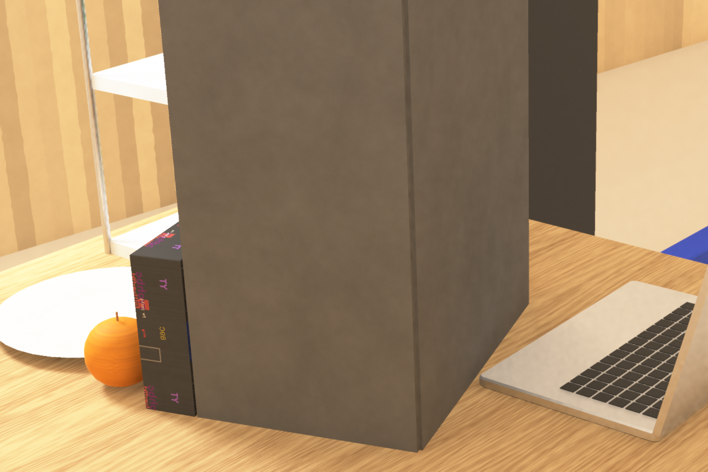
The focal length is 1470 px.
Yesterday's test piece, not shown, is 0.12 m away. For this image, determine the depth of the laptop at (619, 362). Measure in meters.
Estimated at 1.54 m.
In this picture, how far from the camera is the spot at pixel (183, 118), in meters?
Close to 1.38 m.
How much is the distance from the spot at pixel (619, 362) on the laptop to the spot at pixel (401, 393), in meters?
About 0.28 m.
